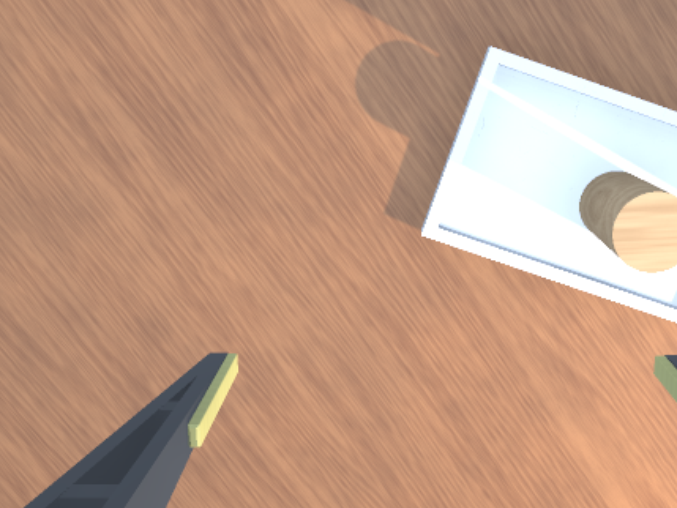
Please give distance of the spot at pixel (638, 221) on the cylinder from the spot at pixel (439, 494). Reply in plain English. Going straight from the spot at pixel (638, 221) on the cylinder to the spot at pixel (439, 494) covers 248 mm.
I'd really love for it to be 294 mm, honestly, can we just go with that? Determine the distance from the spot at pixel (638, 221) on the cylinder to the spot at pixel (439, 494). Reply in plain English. Measured point to point, the spot at pixel (638, 221) on the cylinder and the spot at pixel (439, 494) are 248 mm apart.
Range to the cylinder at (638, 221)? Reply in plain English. The cylinder at (638, 221) has a depth from the camera of 343 mm.
